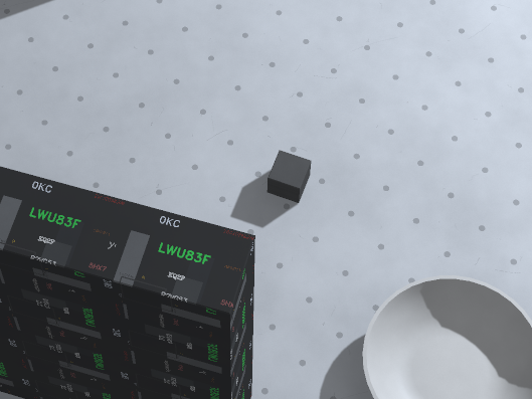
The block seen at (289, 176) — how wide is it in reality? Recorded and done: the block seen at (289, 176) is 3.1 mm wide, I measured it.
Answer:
About 3.1 centimetres, going by the photo. Is 3.1 mm a typo?
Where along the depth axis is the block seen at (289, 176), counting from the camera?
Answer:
134.8 centimetres
